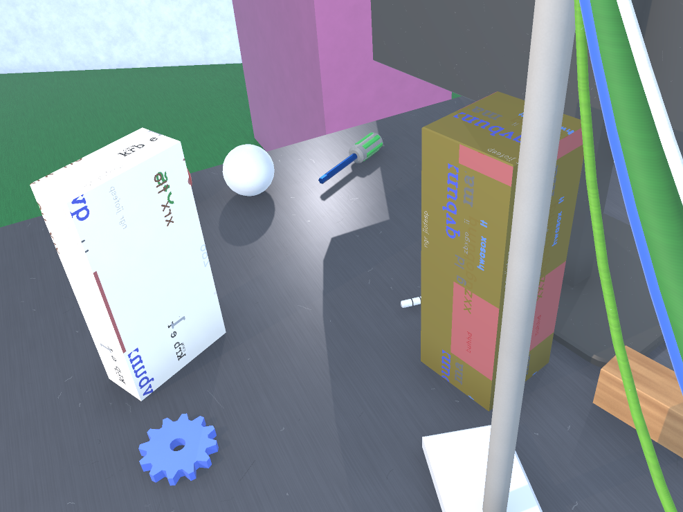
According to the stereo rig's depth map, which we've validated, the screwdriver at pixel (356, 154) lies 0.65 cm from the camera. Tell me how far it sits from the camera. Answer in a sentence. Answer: It looks closer to 77.8 cm, so I'd double-check that 0.65 cm.
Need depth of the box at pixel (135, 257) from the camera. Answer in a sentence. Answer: The box at pixel (135, 257) sits about 46.3 cm away.
